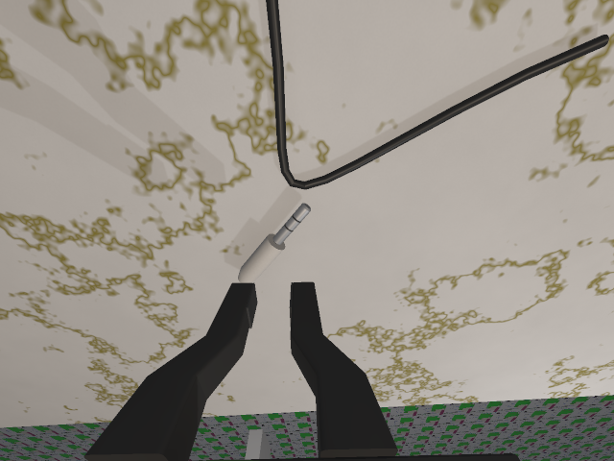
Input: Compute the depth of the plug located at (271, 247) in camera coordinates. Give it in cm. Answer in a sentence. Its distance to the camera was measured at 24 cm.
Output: The camera is 24 cm from the plug located at (271, 247).
